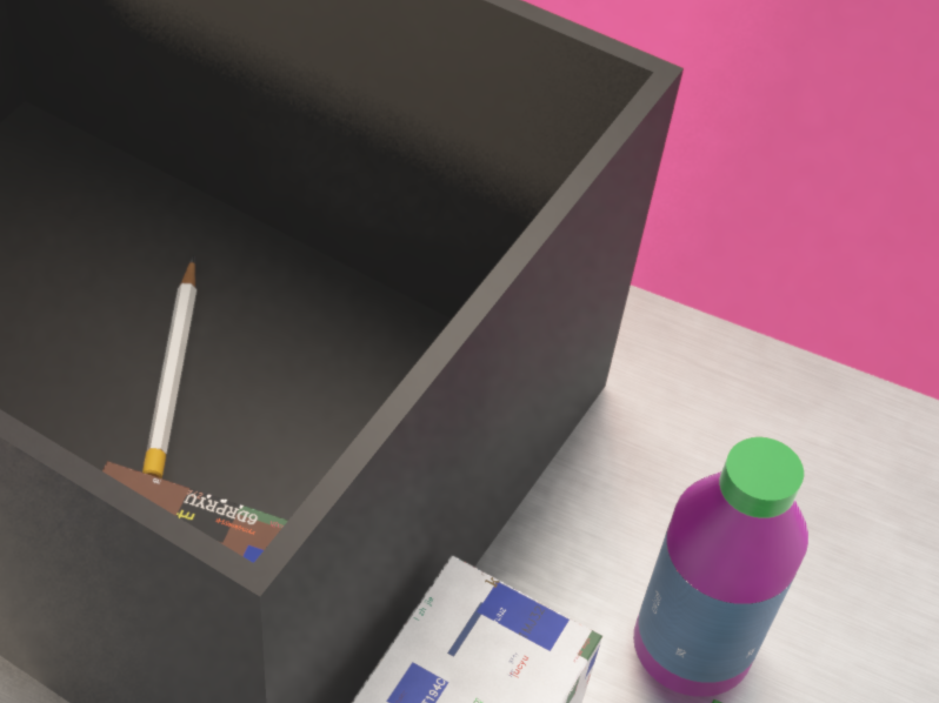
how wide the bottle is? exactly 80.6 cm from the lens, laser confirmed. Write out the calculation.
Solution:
Depth = 80.6 cm (given)
Opposite edges: (665, 537), (785, 594)
Apparent span = sqrt((785 - 665)^2 + (594 - 537)^2) = 133 px
Focal length: about 1600 px
Real span = depth * apparent span / focal length = 80.6 * 133 / 1600 = 6.7 cm
